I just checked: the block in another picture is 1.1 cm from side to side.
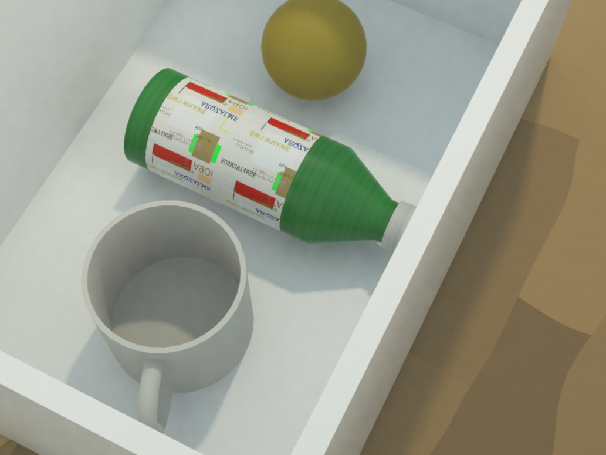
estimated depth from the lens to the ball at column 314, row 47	60.1 cm
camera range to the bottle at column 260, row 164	56.9 cm
